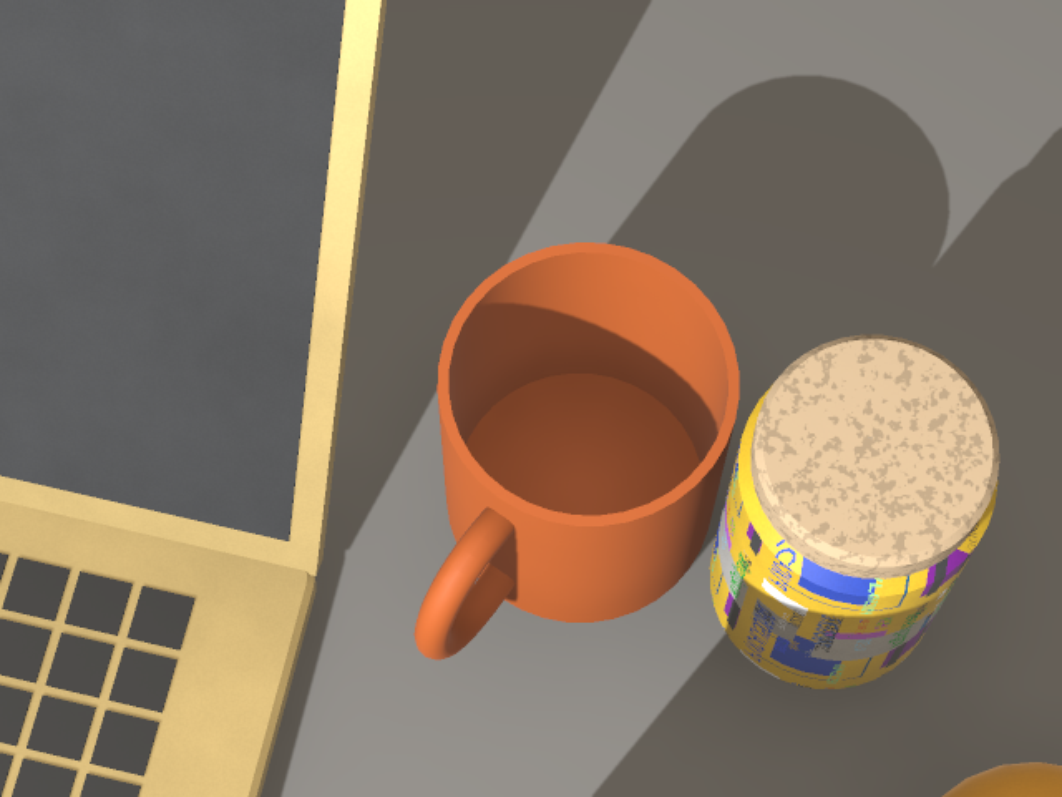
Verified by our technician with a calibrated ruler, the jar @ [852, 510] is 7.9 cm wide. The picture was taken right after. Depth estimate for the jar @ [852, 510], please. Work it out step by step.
True span = 7.9 cm (given)
Opposite edges: (741, 446), (958, 575)
Apparent span = √((958 − 741)² + (575 − 446)²) = 252 px
Focal length ≈ 2580 px
Distance from the camera = focal length × true span / apparent span = 2580 × 7.9 / 252 = 80.9 cm
